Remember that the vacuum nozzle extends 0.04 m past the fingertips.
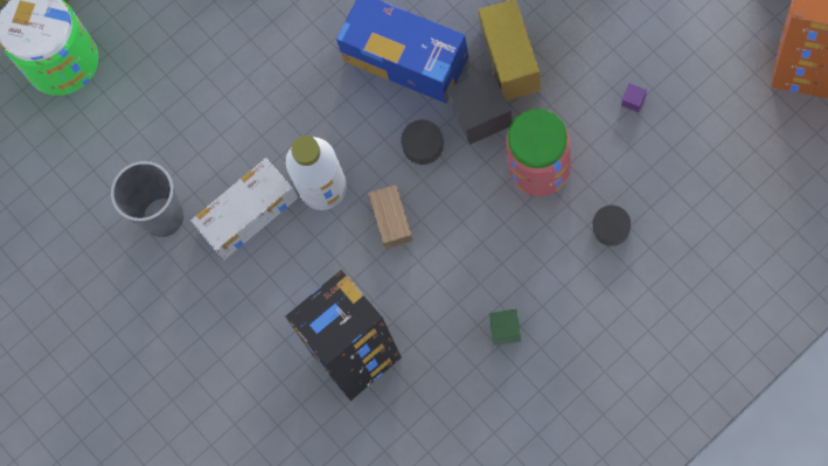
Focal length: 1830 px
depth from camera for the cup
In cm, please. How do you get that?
True size ≈ 8.6 cm
Opposite edges: (118, 175), (182, 218)
Size in pixels = √((182 − 118)² + (218 − 175)²) = 77 px
Depth = focal length × true size ÷ size in pixels = 1830 × 8.6 ÷ 77 = 204.4 cm
